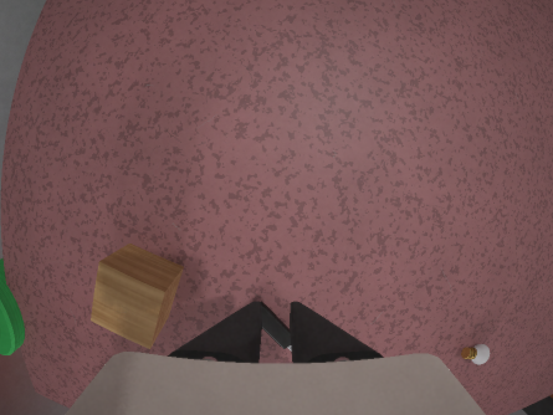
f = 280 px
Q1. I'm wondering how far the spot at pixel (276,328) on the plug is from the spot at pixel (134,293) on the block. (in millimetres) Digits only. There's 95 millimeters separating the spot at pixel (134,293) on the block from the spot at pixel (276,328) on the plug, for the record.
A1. 95

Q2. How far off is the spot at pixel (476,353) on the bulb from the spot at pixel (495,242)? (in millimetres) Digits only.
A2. 105

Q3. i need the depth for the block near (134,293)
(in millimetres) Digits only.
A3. 131

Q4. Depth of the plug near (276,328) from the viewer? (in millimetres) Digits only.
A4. 174

